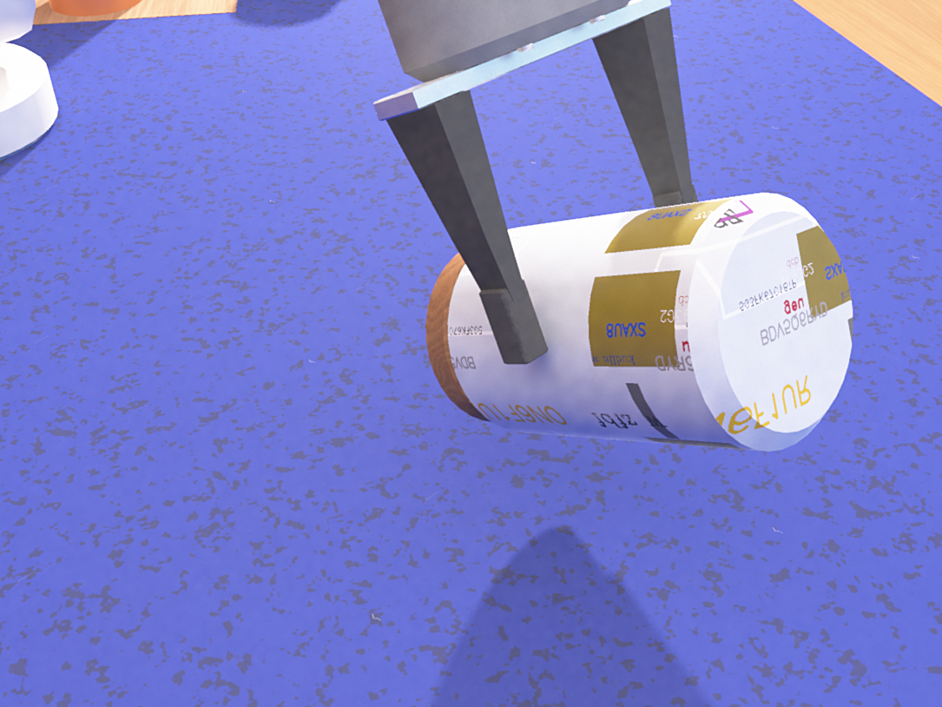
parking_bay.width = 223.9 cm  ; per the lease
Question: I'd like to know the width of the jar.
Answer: 7.5 cm or so.

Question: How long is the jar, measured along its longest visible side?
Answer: Roughly 15.1 cm at its longest.

